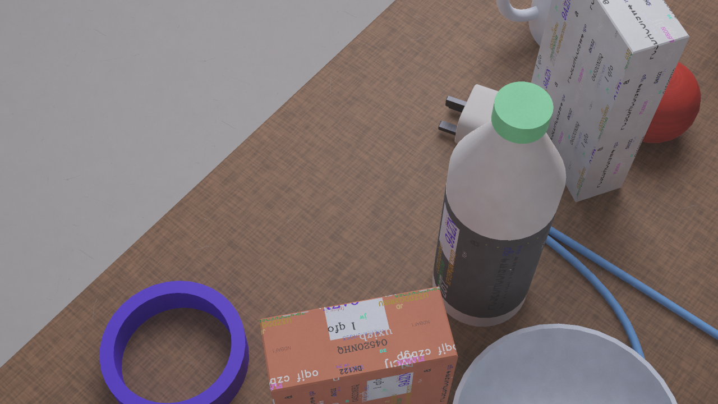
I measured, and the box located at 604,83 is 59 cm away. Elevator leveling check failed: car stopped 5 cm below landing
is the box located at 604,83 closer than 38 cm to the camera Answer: No.
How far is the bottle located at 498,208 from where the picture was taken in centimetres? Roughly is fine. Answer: About 51 cm.
